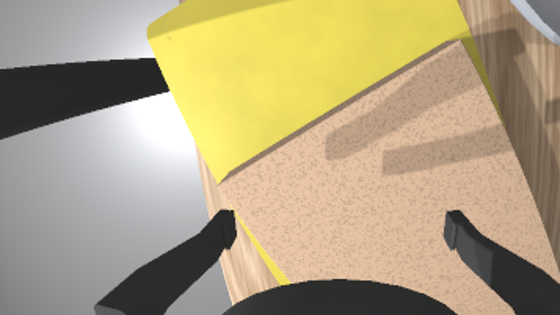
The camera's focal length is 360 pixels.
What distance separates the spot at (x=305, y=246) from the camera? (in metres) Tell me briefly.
Depth: 0.232 m.

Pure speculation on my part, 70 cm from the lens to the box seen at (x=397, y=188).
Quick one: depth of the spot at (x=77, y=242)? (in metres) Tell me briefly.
The camera is 1.437 m from the spot at (x=77, y=242).

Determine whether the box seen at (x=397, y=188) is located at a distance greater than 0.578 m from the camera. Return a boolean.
false

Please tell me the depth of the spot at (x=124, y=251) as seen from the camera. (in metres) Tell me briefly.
Its depth is about 1.396 m.

